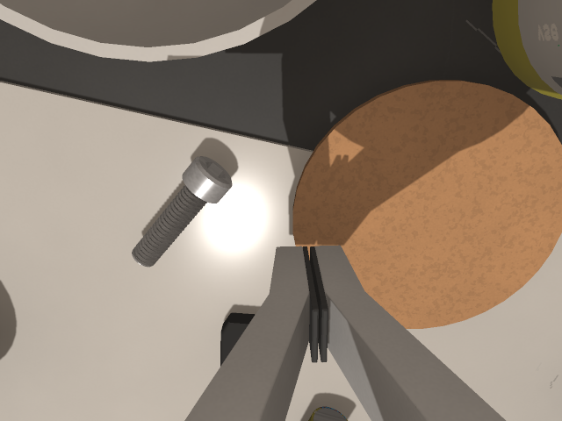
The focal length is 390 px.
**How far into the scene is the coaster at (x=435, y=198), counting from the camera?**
Its depth is about 0.14m.

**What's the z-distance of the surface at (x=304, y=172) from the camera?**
0.13m from the camera.

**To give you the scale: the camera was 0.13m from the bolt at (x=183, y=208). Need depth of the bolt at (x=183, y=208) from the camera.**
The answer is 0.13m.

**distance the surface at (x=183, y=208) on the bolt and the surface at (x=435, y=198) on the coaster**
I get 0.09m.

